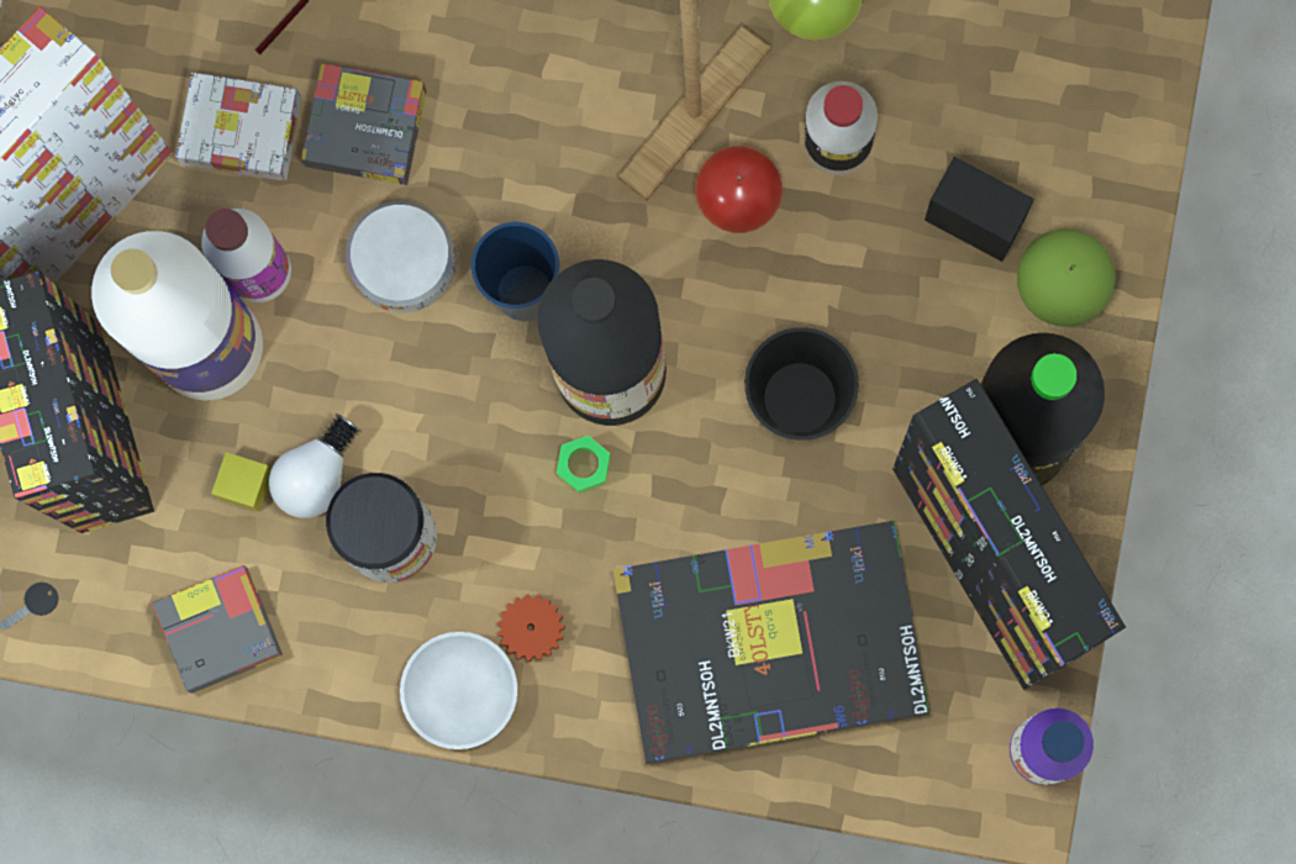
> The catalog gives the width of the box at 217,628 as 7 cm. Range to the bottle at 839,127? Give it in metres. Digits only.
2.15
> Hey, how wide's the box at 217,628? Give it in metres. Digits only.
0.07
